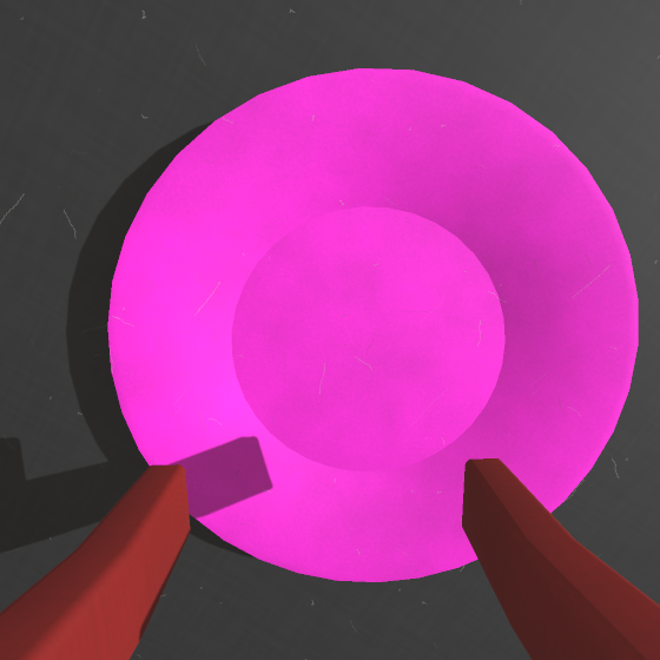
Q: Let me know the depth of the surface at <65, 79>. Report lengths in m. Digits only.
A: 0.143
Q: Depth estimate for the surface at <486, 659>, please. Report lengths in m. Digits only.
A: 0.19
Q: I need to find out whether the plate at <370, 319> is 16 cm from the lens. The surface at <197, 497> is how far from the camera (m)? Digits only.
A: 0.157
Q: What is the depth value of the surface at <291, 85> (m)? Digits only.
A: 0.127
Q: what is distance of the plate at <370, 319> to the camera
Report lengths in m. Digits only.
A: 0.155
